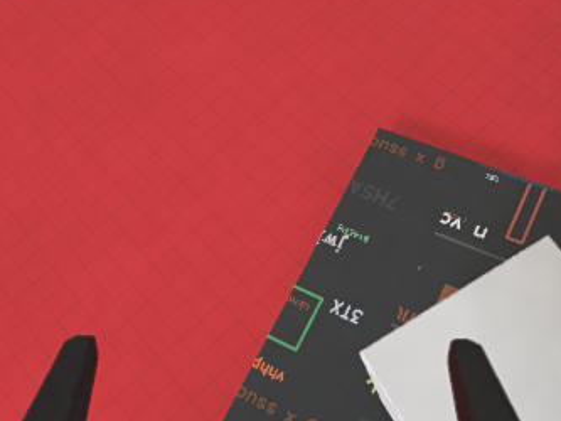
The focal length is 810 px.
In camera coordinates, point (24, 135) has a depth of 14.3 inches.
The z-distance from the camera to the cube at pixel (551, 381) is 8.1 inches.
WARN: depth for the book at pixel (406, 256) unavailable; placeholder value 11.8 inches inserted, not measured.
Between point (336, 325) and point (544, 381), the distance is 3.6 inches.
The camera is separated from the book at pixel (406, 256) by 11.5 inches.
